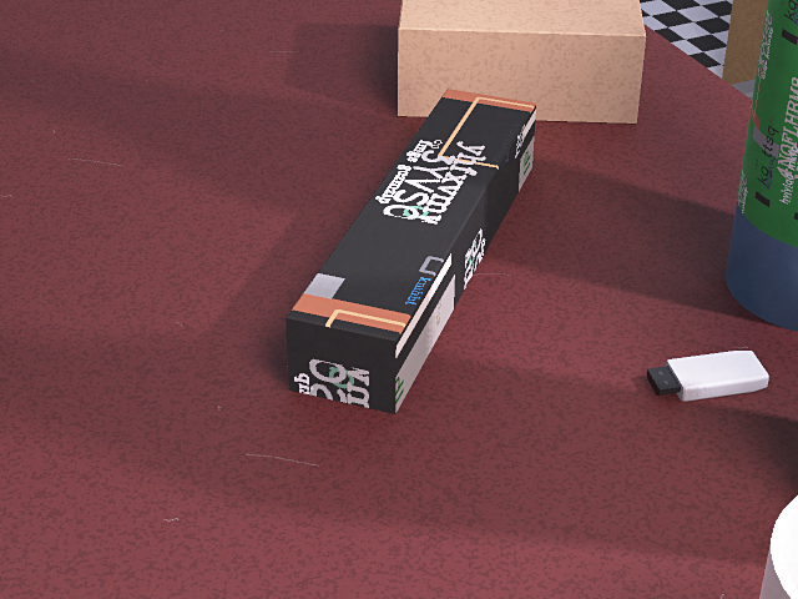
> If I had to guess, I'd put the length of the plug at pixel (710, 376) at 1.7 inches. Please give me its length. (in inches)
1.8 inches.
